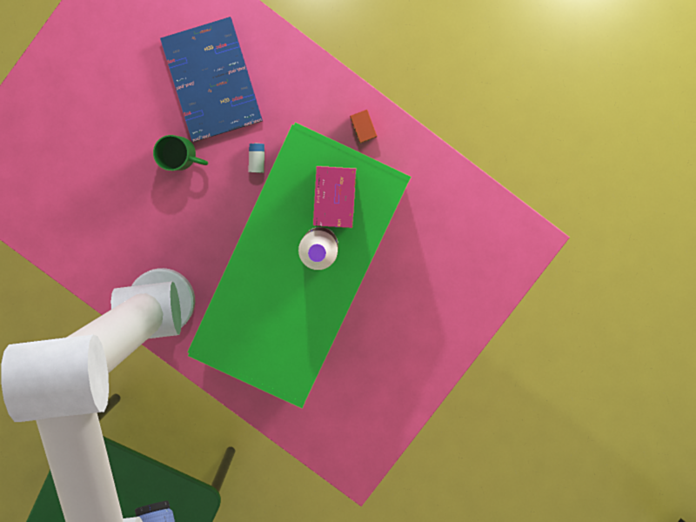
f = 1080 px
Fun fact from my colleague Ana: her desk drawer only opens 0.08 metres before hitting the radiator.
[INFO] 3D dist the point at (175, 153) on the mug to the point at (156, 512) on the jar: 0.76 metres
